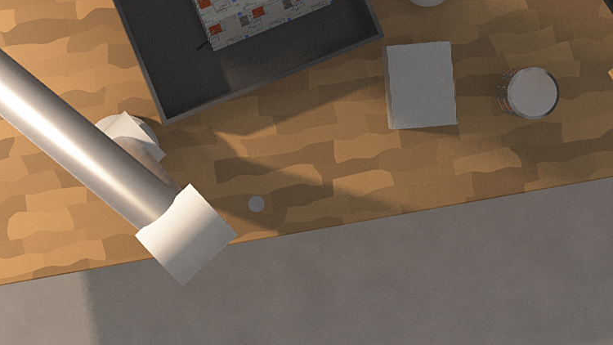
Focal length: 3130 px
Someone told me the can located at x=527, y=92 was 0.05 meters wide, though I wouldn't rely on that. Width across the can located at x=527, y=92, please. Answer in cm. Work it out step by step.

Depth ~ 394.6 cm
Opposite edges: (527, 67), (527, 118)
Apparent size = 118 - 67 = 51 px
Physical size = depth * apparent size / focal length = 394.6 * 51 / 3130 = 6.4 cm
